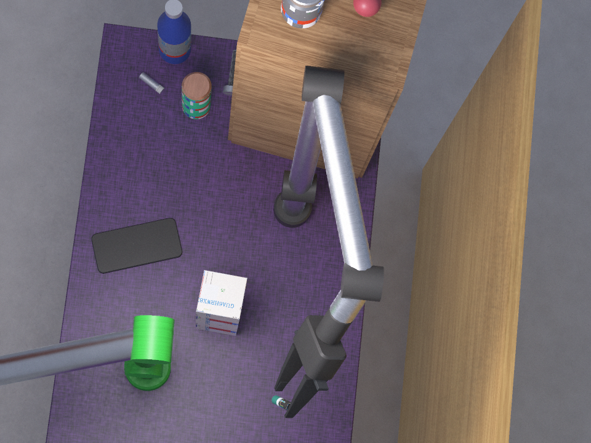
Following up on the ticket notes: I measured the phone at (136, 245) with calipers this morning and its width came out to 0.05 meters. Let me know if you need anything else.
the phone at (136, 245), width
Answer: 0.05 meters
